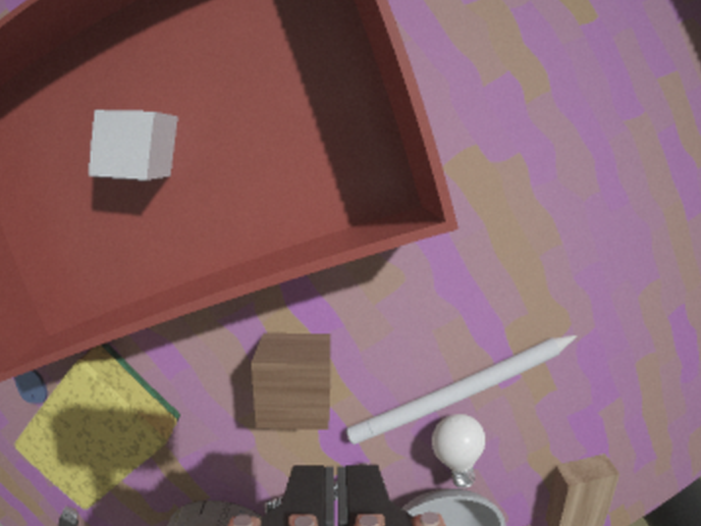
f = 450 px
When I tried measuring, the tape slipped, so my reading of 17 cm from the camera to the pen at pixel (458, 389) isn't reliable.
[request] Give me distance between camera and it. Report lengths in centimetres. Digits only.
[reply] 23.2
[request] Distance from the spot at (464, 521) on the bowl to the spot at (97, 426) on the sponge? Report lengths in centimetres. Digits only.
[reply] 24.4
